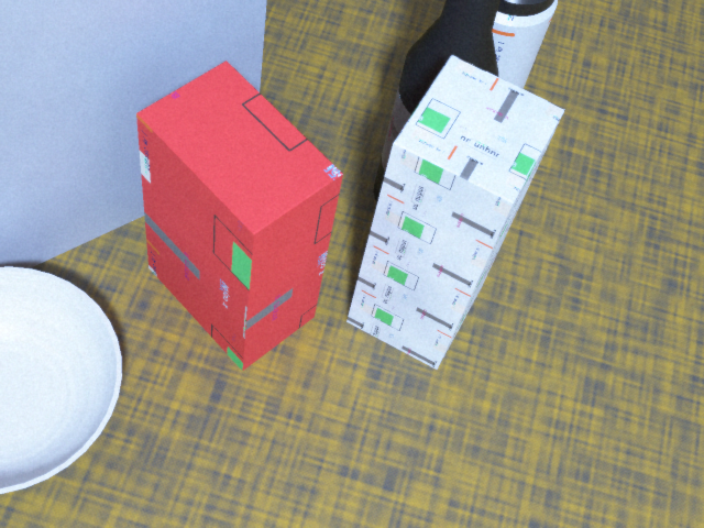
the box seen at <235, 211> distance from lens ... 553 millimeters
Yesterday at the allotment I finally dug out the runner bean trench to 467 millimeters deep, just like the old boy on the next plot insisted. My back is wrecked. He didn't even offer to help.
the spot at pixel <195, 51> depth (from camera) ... 632 millimeters
